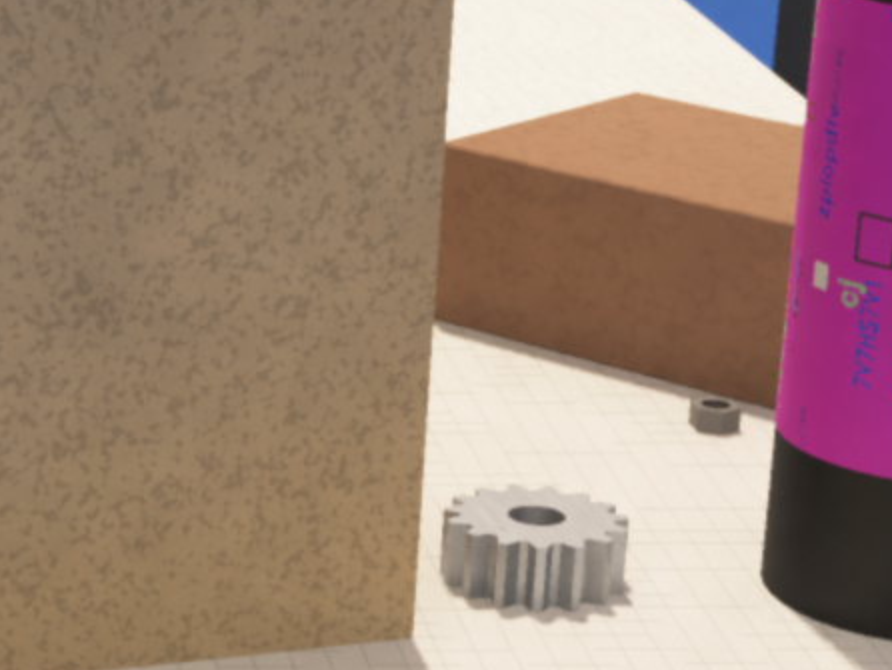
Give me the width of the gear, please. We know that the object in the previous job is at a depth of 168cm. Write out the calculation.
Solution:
Depth ≈ 80.0 cm
Endpoints: (443, 542), (625, 554)
Size in pixels = √((625 − 443)² + (554 − 542)²) = 182 px
Focal length ≈ 3320 px
Physical size = depth × size in pixels / focal length = 80.0 × 182 / 3320 = 4.4 cm
